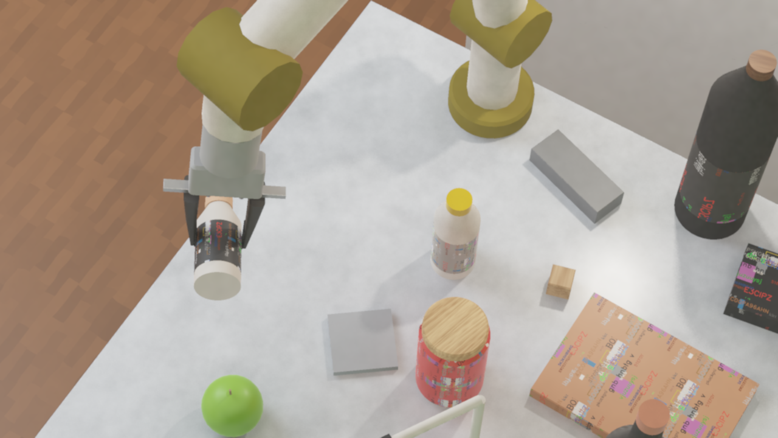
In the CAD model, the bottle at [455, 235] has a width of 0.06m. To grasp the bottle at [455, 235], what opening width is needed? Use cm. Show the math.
Physical size: about 6.0 cm (your figure)
Answer: 6.0 cm
